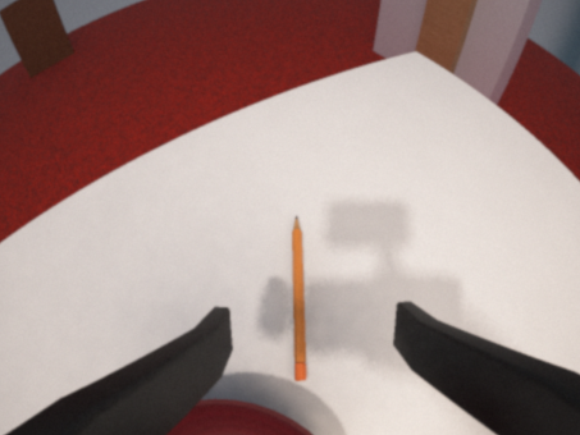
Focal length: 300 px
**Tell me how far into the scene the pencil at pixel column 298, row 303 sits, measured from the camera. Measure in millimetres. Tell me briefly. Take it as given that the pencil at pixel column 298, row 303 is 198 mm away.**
According to the information above, 198 mm.

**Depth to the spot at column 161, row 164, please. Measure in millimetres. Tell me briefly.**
The camera is 277 mm from the spot at column 161, row 164.

